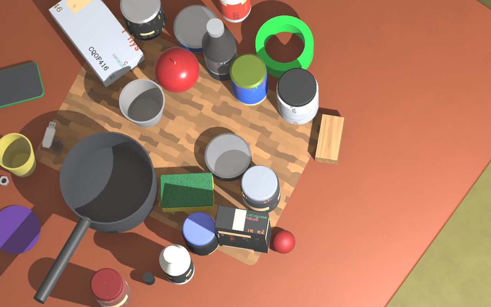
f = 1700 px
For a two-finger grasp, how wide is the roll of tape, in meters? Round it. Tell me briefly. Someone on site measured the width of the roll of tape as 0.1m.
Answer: You said it's 0.1m.
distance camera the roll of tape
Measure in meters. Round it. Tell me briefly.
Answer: Depth: 2.9m.
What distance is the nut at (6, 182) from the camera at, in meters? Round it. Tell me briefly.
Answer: 2.9m from the camera.
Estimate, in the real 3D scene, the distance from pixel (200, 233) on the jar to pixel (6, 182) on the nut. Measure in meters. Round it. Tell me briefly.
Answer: 0.4m
